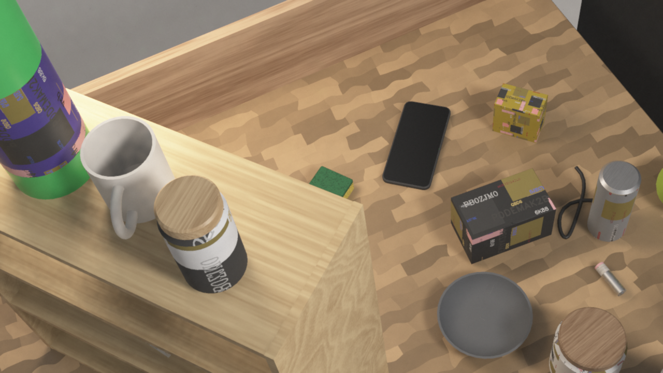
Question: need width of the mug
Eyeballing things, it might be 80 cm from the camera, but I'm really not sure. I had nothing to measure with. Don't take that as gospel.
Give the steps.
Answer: Depth: about 84.2 cm
Edge pixels: (97, 188), (164, 156)
Size in the image = sqrt((164 - 97)^2 + (188 - 156)^2) = 74 px
Focal length: about 930 px
Actual size = depth * size in the image / focal length = 84.2 * 74 / 930 = 6.7 cm
